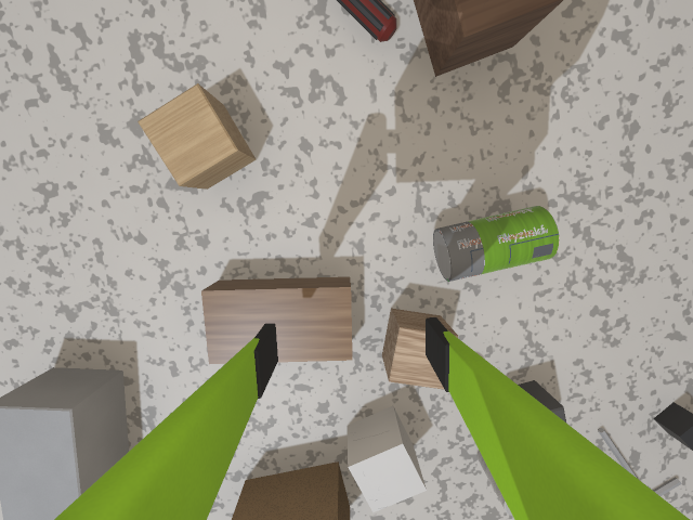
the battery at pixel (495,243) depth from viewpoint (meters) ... 0.175
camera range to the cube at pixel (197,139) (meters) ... 0.16
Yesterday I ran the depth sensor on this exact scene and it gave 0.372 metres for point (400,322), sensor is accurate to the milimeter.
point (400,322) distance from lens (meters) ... 0.372
